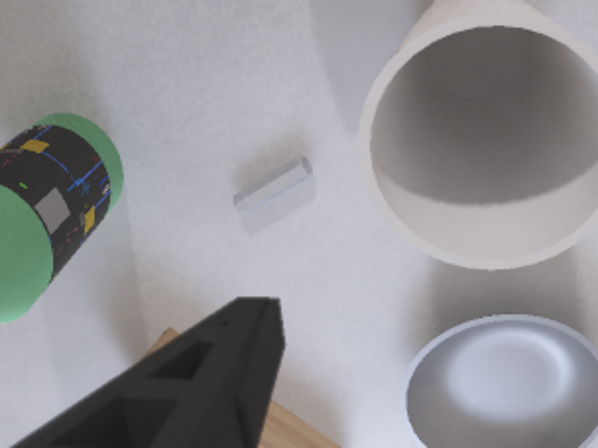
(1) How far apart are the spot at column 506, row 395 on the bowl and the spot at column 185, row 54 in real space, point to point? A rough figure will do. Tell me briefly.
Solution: ~21 centimeters
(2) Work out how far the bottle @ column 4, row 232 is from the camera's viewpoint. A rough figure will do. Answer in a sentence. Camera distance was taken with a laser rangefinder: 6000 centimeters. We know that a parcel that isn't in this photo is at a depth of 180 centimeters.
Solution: I think there's been a mix-up: it looks like 24 centimeters, not 6000 centimeters.
